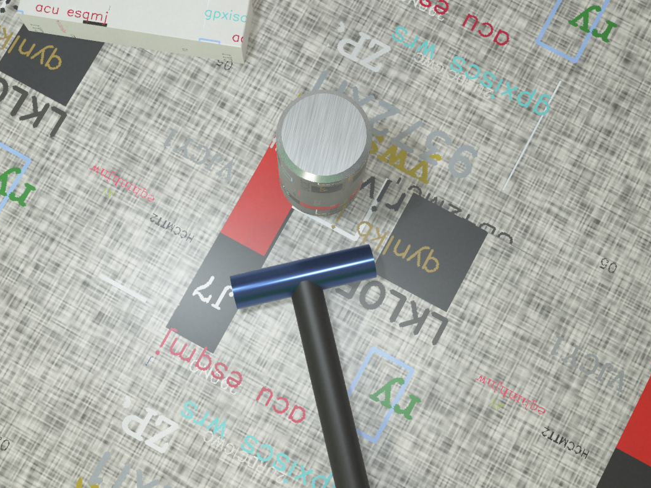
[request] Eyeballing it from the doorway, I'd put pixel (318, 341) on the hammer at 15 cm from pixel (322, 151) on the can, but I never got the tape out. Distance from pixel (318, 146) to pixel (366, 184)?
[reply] 12.9 cm
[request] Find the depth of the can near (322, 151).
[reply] 69.1 cm
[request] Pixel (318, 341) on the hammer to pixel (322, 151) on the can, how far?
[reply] 15.5 cm
